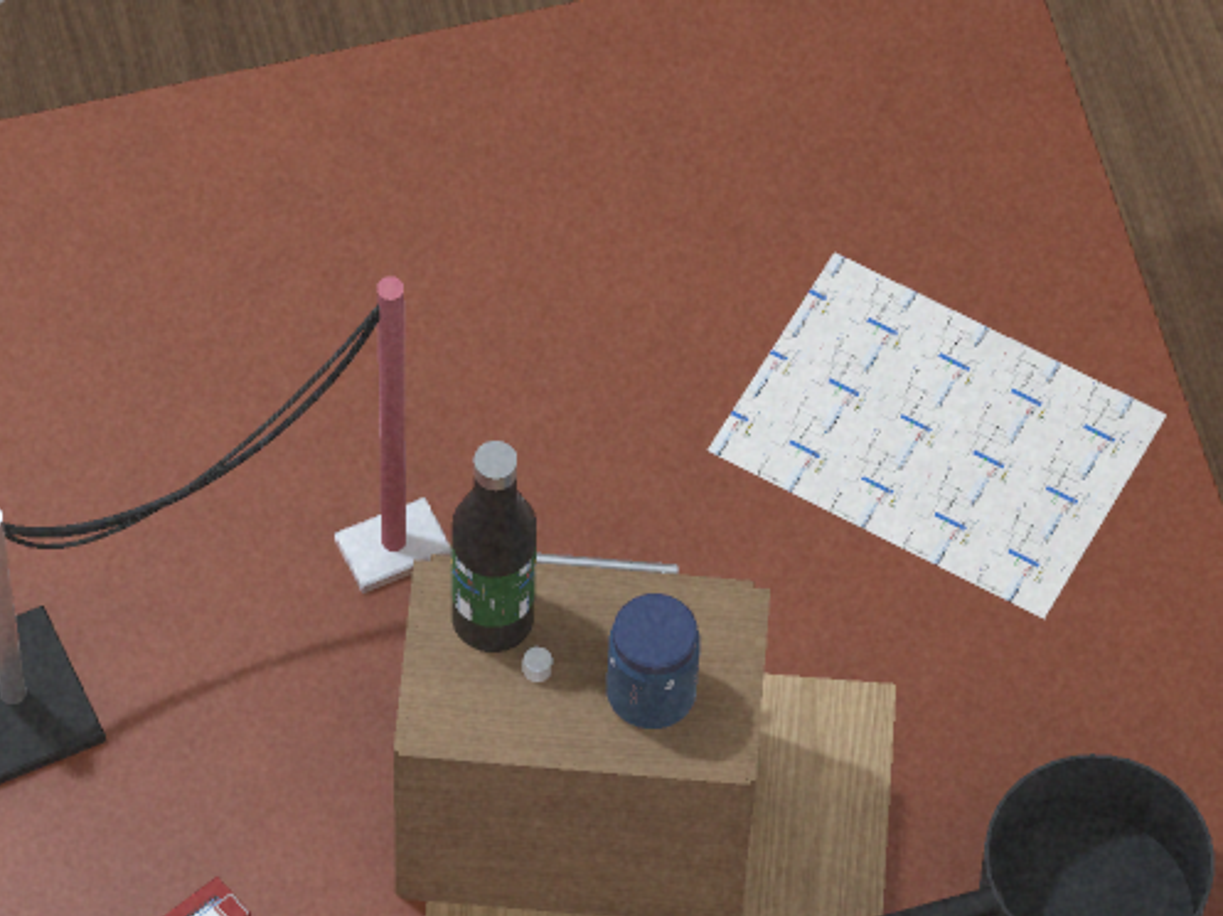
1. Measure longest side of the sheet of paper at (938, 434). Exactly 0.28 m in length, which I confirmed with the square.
0.28 m
